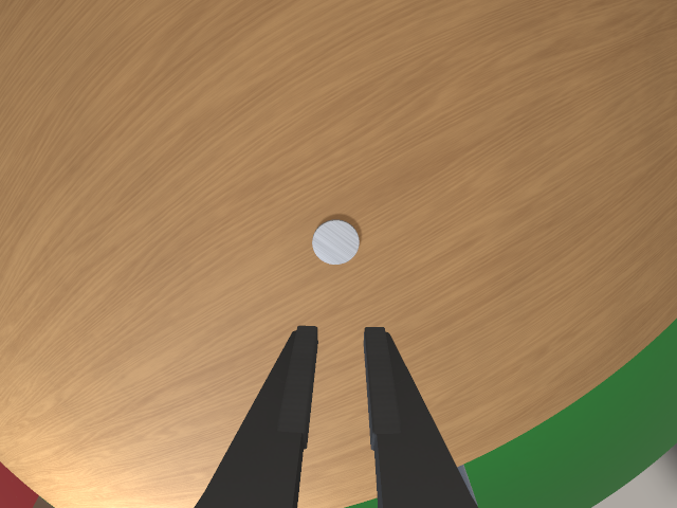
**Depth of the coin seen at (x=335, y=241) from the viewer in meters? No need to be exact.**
0.19m

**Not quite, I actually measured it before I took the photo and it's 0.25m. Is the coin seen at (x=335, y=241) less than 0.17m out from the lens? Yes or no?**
No

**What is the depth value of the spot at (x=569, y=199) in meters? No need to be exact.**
0.25m

